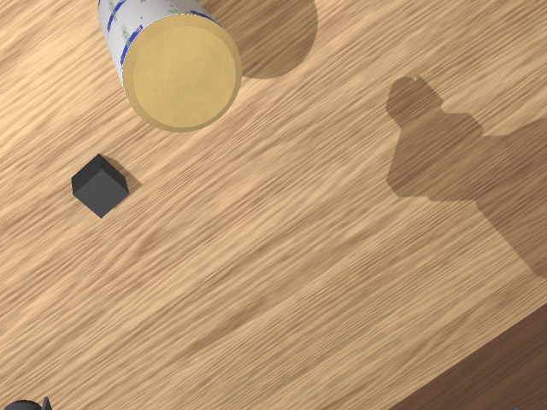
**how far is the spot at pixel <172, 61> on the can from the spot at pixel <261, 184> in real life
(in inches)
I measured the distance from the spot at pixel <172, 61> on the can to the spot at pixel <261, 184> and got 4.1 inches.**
4.1

